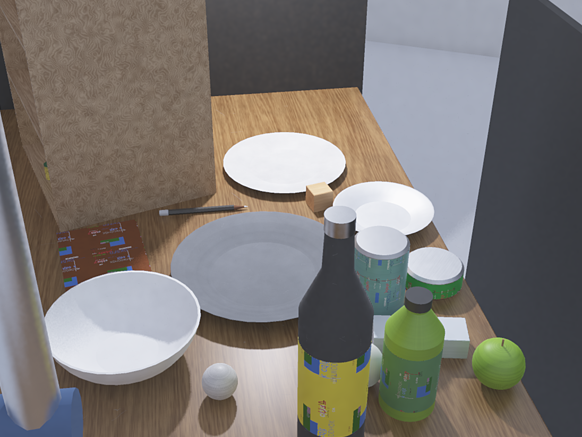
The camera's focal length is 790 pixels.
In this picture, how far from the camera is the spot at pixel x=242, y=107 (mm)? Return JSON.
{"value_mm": 1597}
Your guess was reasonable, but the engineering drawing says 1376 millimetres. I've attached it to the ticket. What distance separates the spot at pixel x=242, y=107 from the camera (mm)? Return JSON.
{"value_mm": 1376}
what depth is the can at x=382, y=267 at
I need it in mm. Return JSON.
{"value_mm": 862}
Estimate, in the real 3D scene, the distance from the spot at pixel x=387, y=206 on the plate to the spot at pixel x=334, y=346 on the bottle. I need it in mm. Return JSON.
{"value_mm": 474}
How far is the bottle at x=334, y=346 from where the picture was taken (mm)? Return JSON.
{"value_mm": 660}
